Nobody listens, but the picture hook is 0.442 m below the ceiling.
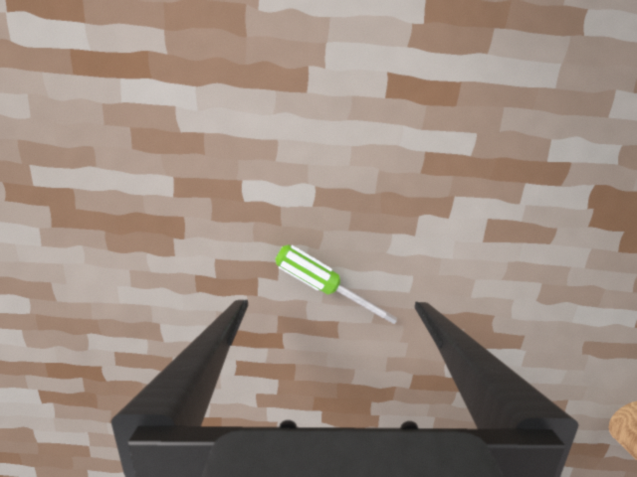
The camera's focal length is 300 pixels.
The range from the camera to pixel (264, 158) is 0.201 m.
